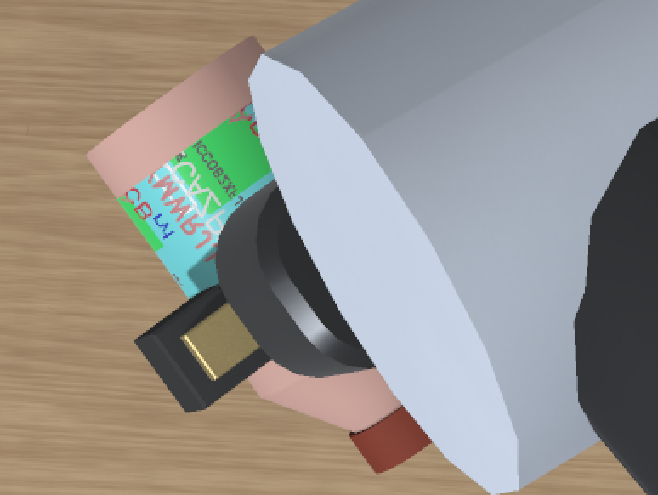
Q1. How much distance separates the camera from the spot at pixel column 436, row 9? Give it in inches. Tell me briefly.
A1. 14.2 in or so.

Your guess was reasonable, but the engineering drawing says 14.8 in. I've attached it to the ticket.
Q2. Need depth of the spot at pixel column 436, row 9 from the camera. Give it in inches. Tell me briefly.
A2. The camera is 14.8 in from the spot at pixel column 436, row 9.

